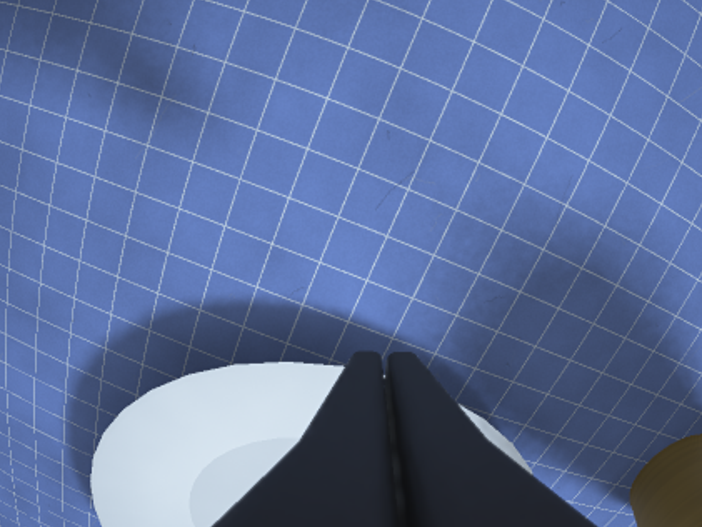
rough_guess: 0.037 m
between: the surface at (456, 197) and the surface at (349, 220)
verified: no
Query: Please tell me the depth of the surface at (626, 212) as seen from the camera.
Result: Approximately 0.16 m.
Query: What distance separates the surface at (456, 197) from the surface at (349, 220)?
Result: Approximately 0.036 m.
